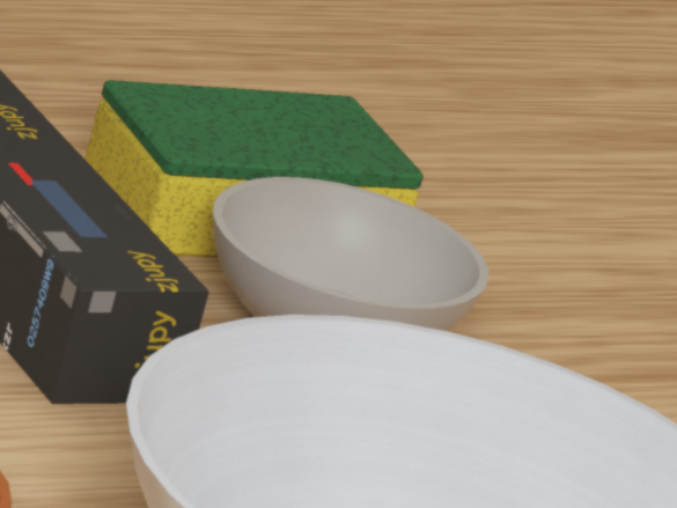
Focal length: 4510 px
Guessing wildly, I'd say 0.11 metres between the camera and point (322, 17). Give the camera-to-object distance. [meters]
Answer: 1.72 metres.
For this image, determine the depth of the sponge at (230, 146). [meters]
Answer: 1.49 metres.
